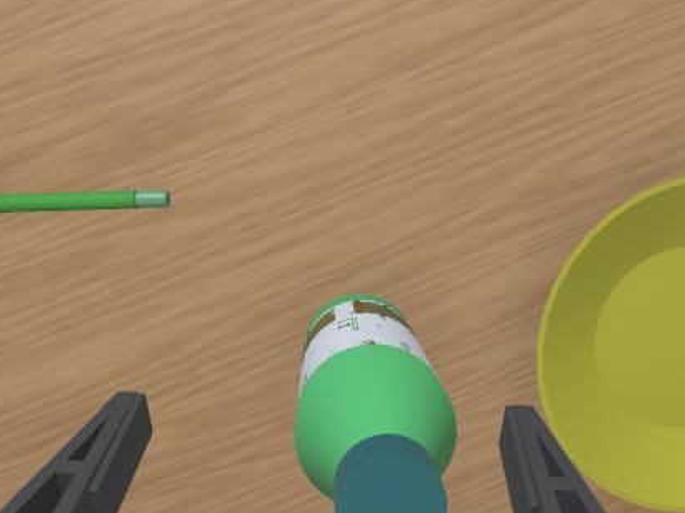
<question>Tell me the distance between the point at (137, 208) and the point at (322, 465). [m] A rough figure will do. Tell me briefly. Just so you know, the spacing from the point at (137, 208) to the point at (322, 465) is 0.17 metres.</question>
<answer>Based on your figure, 0.17 metres.</answer>
